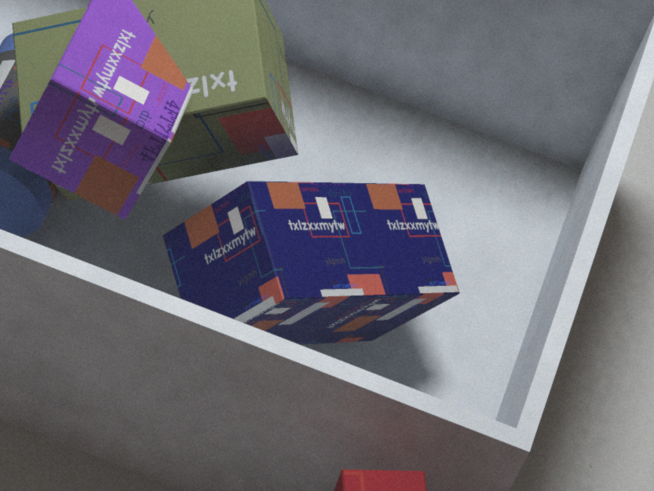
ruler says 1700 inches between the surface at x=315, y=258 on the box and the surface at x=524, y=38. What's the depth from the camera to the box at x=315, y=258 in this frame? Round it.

Approximately 44 inches

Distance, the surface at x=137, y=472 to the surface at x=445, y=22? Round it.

Approximately 12 inches

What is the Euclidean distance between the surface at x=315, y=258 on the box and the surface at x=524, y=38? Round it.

I think there's been a mix-up: it looks like 8 inches, not 1700 inches.

